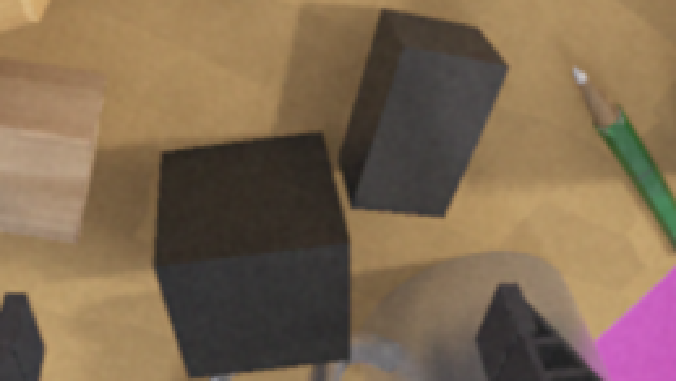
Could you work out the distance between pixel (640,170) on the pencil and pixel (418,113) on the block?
3 inches
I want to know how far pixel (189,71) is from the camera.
6 inches
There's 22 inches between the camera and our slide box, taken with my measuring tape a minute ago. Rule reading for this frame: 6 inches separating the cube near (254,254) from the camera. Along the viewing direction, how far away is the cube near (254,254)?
6 inches
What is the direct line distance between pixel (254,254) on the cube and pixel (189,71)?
2 inches
